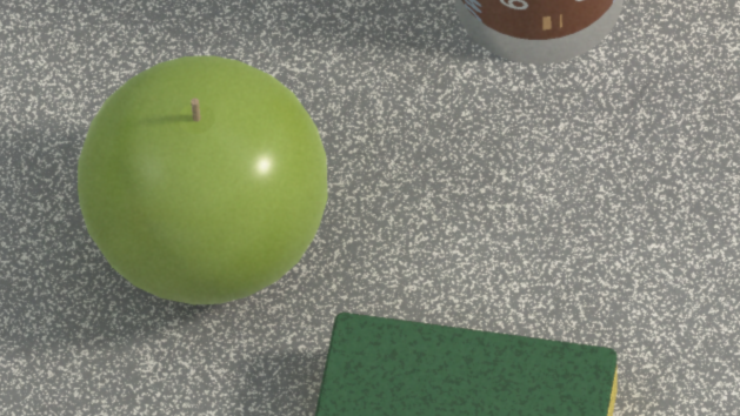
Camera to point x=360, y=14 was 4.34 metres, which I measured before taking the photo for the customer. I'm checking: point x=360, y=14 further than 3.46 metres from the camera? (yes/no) yes
